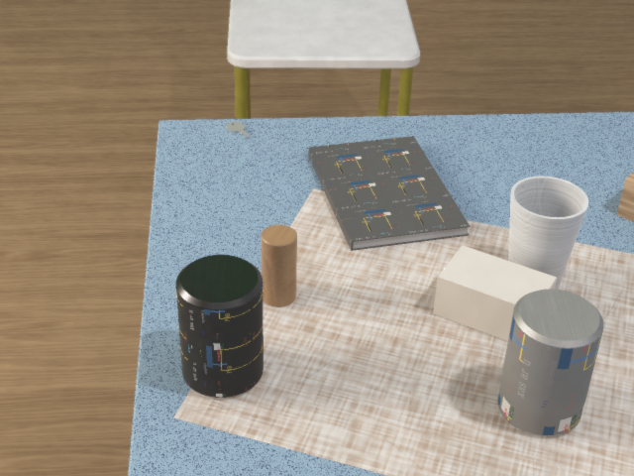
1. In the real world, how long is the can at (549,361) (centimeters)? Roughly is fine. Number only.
13
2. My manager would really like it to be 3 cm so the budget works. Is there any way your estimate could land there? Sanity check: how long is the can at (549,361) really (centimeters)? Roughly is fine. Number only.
13
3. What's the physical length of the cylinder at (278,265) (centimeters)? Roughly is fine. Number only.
8
